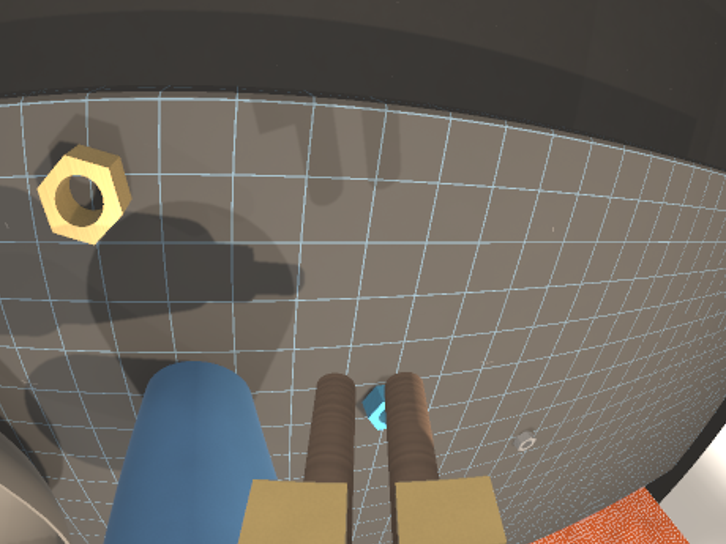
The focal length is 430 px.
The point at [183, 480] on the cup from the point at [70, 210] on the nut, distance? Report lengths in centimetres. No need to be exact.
11 centimetres
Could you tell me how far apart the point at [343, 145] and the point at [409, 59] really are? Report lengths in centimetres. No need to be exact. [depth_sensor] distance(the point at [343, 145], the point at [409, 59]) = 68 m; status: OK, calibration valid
That 68 m doesn't fit this picture. I'd estimate 68 centimetres.
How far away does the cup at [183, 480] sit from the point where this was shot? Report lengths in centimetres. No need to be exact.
14 centimetres
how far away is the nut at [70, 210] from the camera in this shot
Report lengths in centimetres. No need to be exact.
14 centimetres
